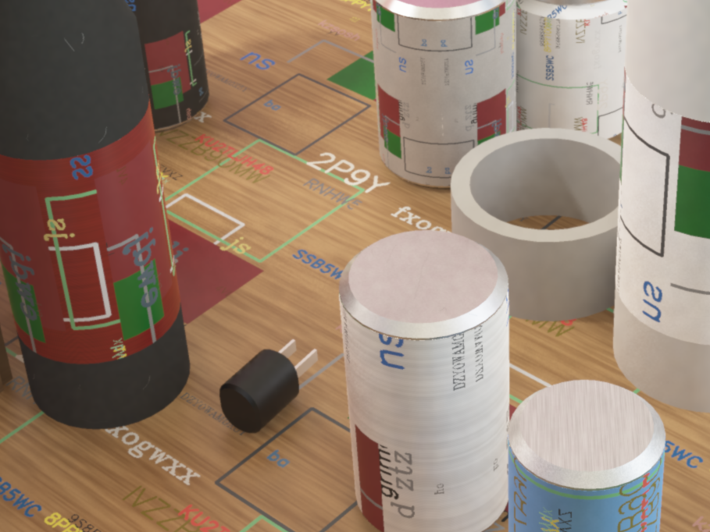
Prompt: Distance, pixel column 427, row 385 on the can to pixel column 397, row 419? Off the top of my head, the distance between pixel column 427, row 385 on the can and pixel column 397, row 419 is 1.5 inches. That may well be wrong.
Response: 0.9 inches

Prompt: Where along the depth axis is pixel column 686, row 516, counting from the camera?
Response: 29.4 inches

